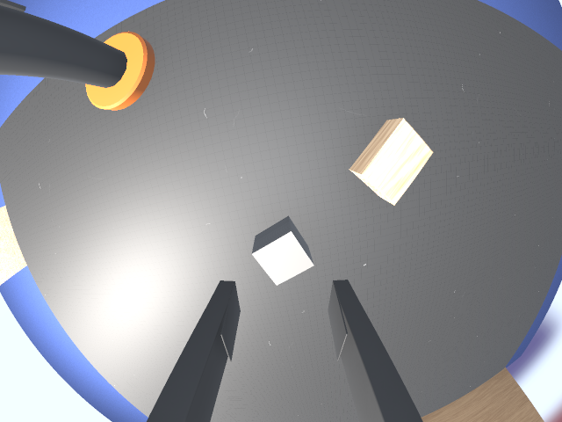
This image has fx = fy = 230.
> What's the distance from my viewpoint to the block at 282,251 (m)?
0.201 metres
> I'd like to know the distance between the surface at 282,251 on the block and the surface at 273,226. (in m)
0.039 metres
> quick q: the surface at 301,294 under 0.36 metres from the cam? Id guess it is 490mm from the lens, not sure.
yes
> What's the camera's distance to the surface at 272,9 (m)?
0.168 metres
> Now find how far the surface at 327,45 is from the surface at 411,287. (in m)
0.315 metres
